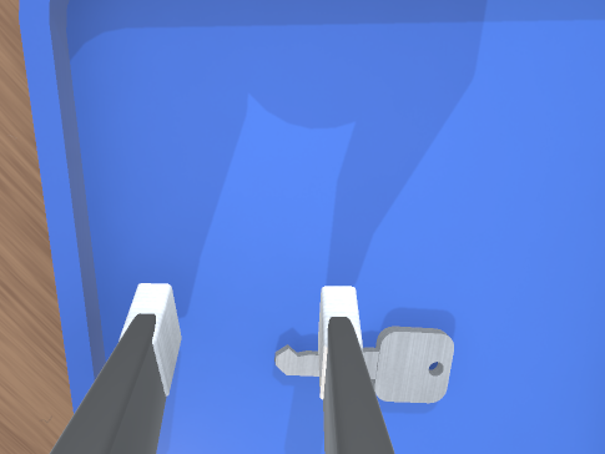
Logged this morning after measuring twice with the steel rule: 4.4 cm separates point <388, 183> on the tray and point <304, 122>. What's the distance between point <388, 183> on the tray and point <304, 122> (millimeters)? 44 millimetres.
